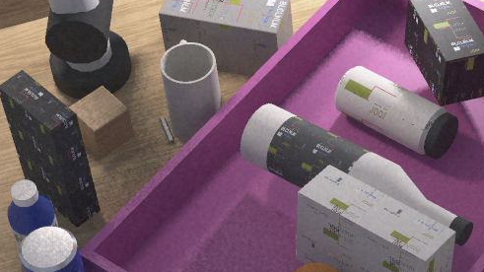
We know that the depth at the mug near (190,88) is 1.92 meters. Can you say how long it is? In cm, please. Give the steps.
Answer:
Depth = 192.0 cm (from the question)
Endpoints: (184, 41), (199, 129)
Apparent size = sqrt((199 - 184)**2 + (129 - 41)**2) = 89 px
Focal length ~ 1690 px
Actual size = depth * apparent size / focal length = 192.0 * 89 / 1690 = 10.1 cm
